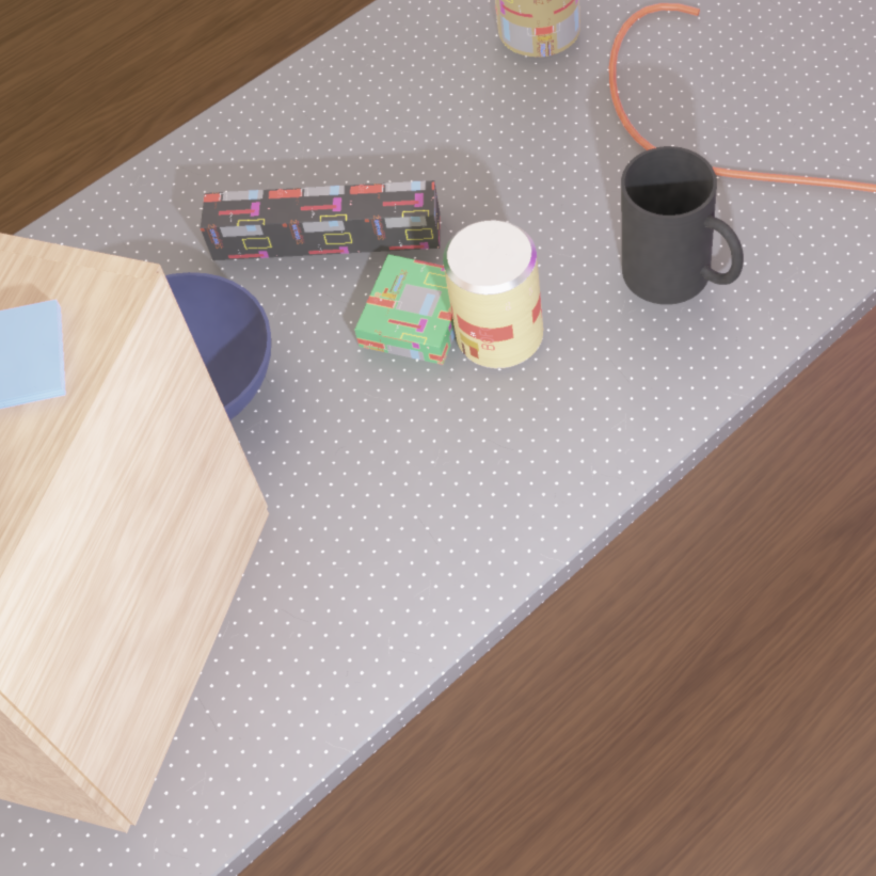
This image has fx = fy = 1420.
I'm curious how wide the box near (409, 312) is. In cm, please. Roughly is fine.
7

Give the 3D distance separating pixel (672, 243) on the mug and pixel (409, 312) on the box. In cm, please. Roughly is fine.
23

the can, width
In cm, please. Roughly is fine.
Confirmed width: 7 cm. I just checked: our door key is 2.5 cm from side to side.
7

